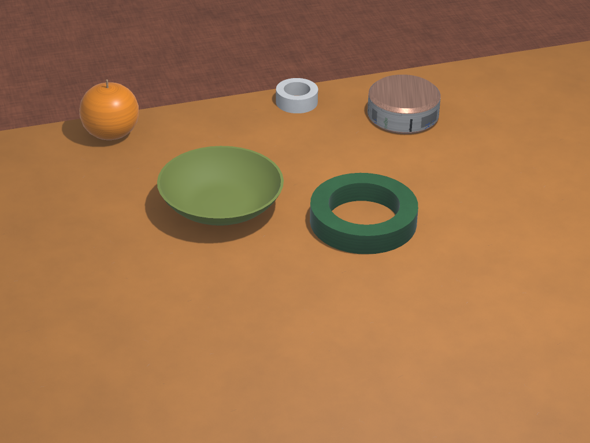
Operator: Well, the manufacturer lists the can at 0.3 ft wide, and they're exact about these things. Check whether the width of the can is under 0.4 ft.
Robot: yes
